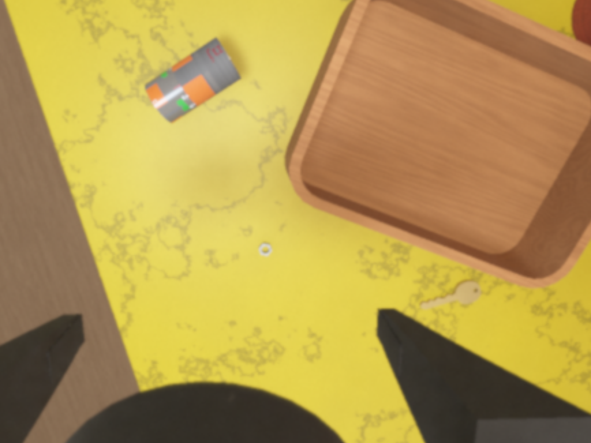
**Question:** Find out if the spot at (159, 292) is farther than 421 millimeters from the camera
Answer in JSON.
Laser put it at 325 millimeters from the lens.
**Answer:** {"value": false}

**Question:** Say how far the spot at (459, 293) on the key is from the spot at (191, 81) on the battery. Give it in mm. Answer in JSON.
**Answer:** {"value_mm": 304}

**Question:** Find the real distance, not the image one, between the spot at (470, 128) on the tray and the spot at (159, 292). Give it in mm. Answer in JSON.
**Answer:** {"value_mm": 312}

